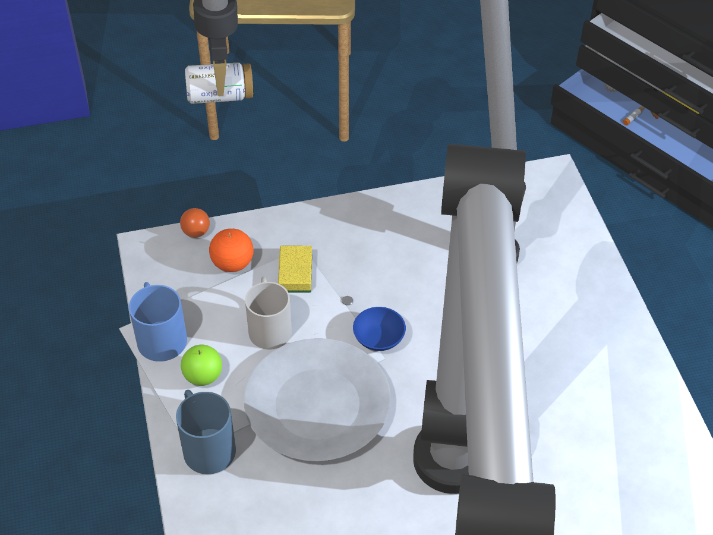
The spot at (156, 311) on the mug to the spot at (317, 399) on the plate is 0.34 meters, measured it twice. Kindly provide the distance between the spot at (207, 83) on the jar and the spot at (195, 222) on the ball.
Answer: About 0.3 meters.
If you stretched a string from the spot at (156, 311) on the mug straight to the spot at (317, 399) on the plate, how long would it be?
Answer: 0.34 meters.
